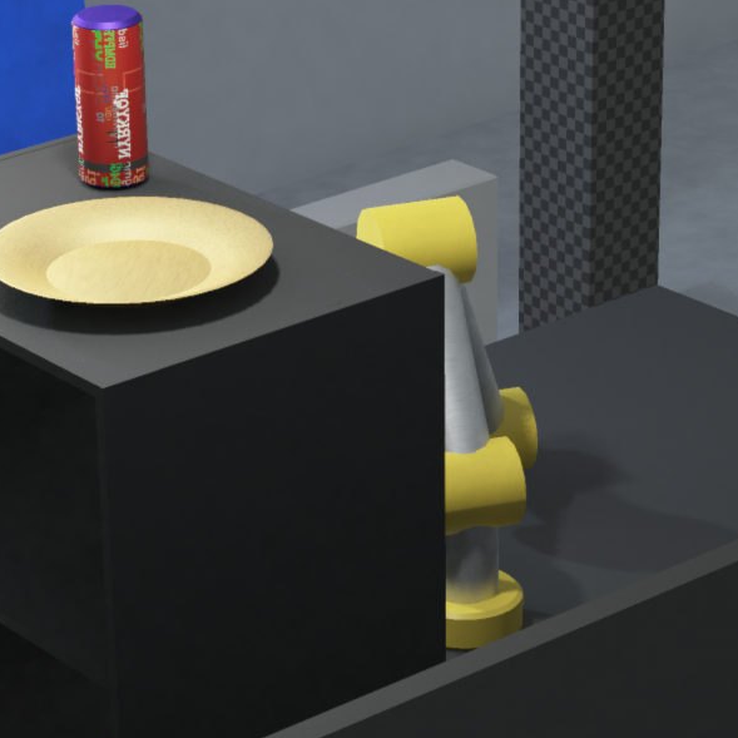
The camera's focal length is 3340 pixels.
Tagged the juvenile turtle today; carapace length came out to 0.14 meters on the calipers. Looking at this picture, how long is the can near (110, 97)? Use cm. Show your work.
Depth ≈ 253.0 cm
Endpoints: (106, 5), (114, 189)
Size in the image = √((114 - 106)² + (189 - 5)²) = 184 px
Real size = depth × size in the image / focal length = 253.0 × 184 / 3340 = 13.9 cm
